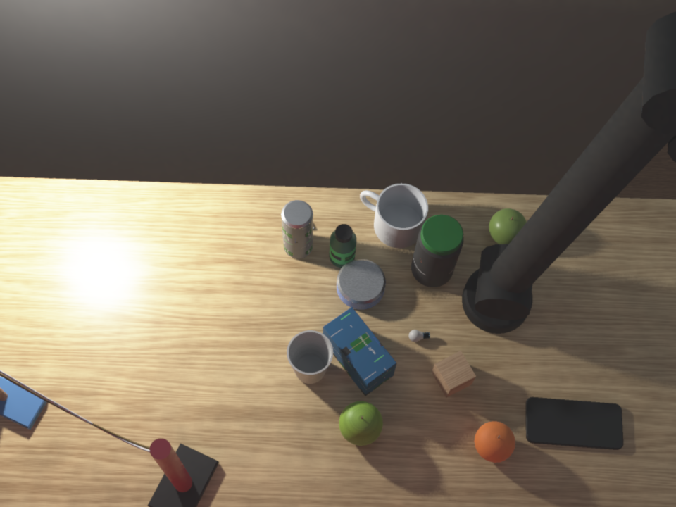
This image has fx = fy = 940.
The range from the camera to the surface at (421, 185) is 231 centimetres.
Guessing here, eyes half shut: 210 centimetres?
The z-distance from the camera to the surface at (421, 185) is 231 centimetres.
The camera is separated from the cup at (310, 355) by 161 centimetres.
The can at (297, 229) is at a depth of 157 centimetres.
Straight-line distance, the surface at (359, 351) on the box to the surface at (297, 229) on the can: 23 centimetres.
